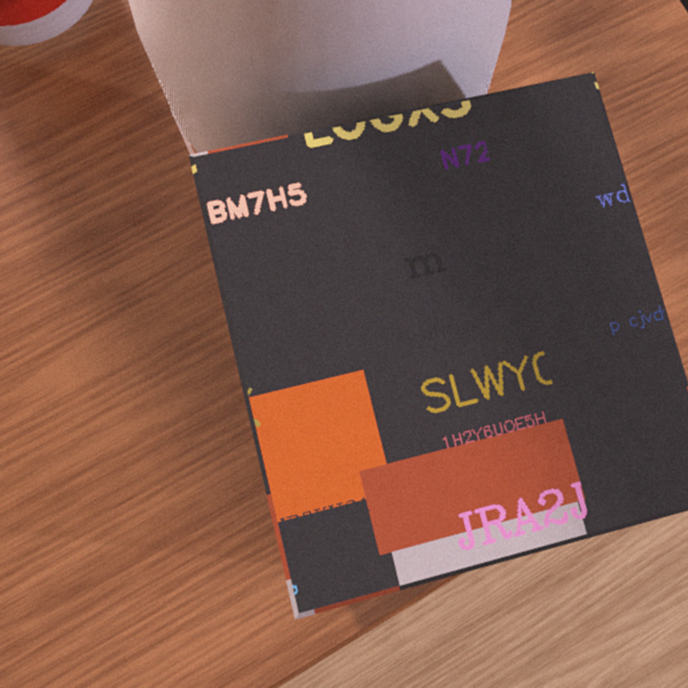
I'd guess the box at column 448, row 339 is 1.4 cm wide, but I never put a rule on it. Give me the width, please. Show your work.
Distance from the camera ≈ 16.3 cm
Endpoints: (242, 387), (654, 273)
Apparent span = √((654 - 242)² + (387 - 273)²) = 427 px
Focal length ≈ 990 px
Actual span = distance from the camera × apparent span / focal length = 16.3 × 427 / 990 = 7.0 cm
